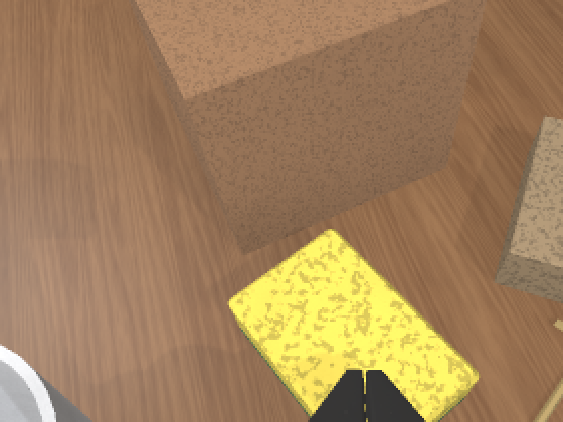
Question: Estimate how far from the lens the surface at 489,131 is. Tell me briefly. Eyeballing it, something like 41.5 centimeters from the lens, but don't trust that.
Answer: Estimated at 27.4 centimeters.

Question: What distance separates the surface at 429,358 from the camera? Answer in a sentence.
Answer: It's 17.7 centimeters away.

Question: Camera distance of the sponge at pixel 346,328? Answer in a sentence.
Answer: I'd say 18.8 centimeters.

